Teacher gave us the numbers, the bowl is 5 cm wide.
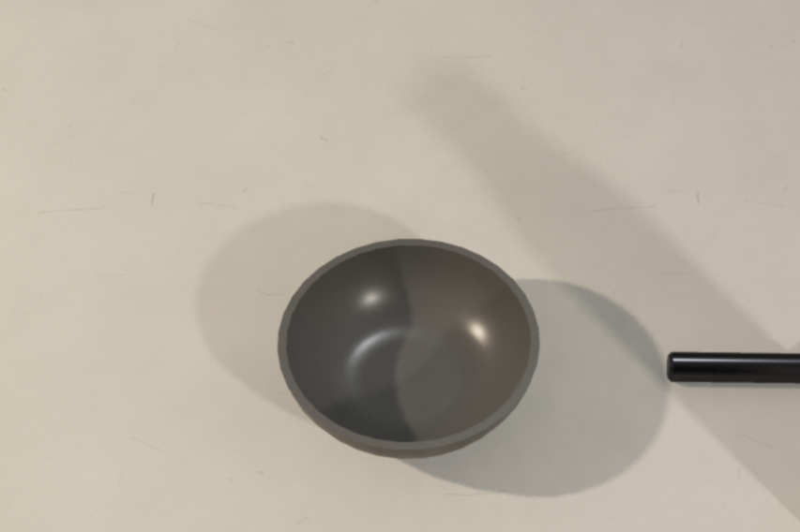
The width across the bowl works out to 5 cm.
